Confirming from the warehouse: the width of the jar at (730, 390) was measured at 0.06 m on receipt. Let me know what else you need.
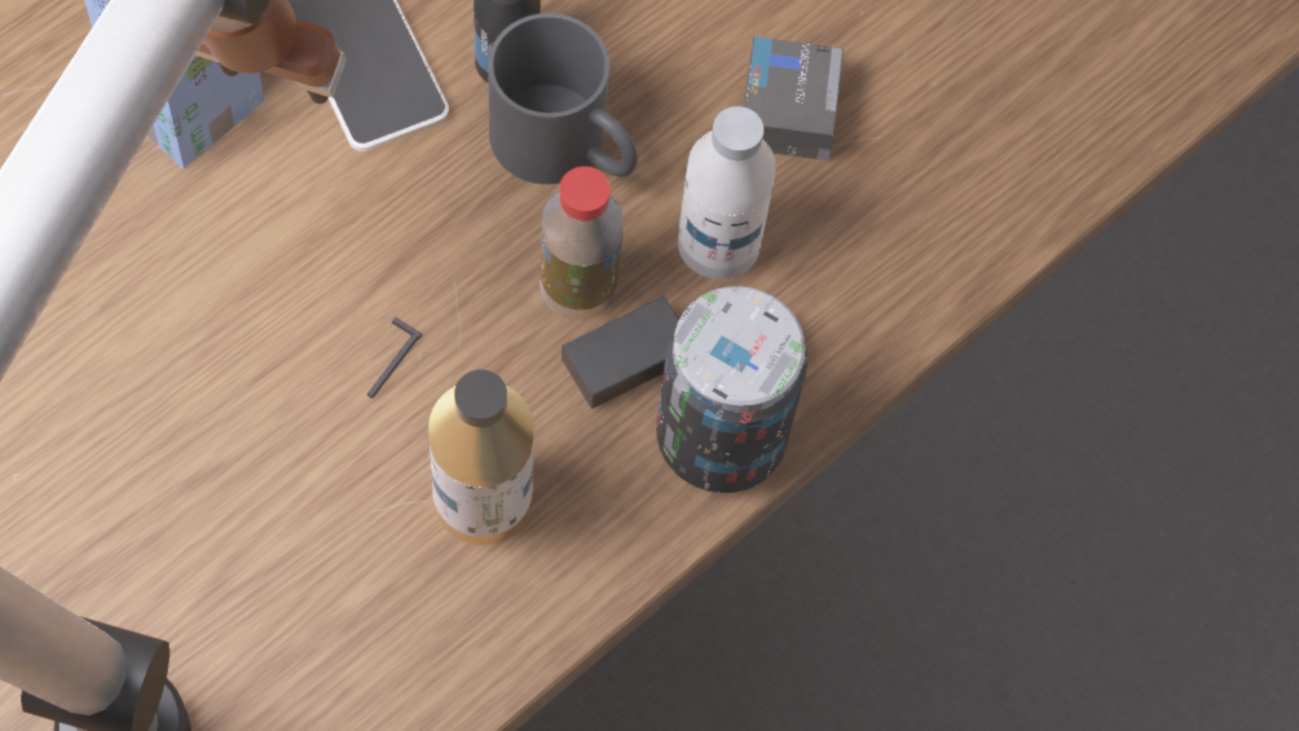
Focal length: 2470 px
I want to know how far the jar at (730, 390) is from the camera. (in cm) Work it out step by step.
Real size ≈ 6.0 cm, as given
Opposite edges: (664, 373), (796, 406)
Size in the image = sqrt((796 - 664)^2 + (406 - 373)^2) = 136 px
Depth = focal length * real size / size in the image = 2470 * 6.0 / 136 = 109.0 cm
